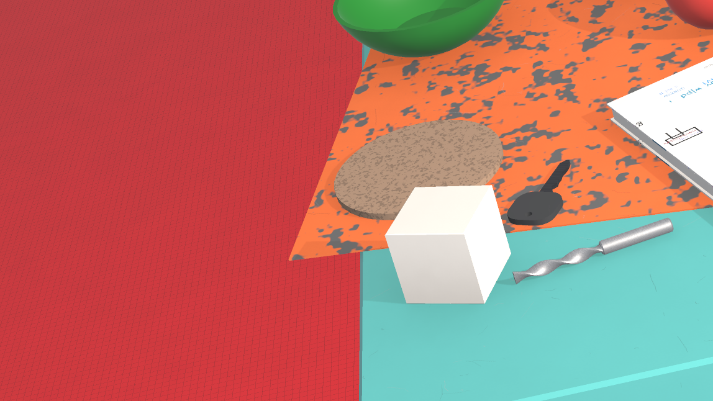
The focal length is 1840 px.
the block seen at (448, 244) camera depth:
87.9 cm
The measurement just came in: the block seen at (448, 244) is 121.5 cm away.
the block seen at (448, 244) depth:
121.5 cm
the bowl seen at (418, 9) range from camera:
163.8 cm
